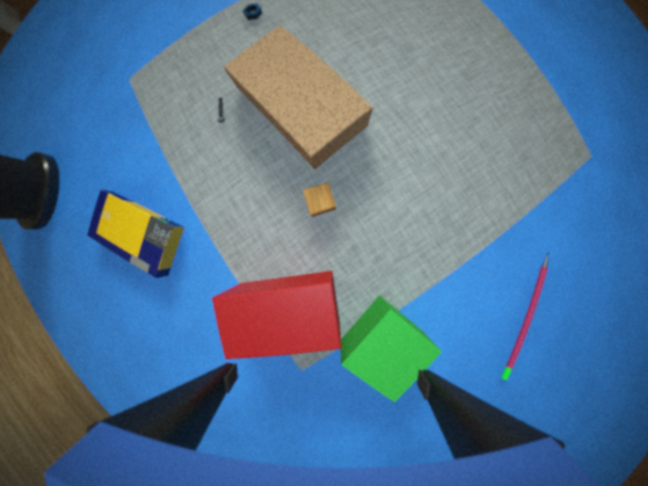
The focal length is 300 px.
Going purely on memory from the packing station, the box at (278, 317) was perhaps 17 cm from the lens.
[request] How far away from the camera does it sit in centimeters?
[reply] About 16.7 cm
